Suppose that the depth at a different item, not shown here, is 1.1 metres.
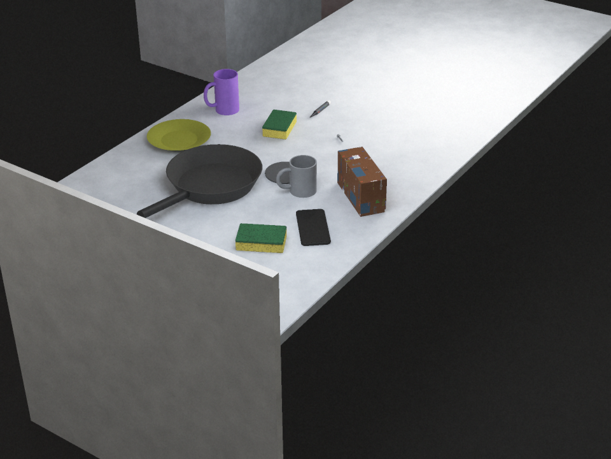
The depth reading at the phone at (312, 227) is 2.59 metres.
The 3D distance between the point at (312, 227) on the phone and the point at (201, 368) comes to 0.43 metres.
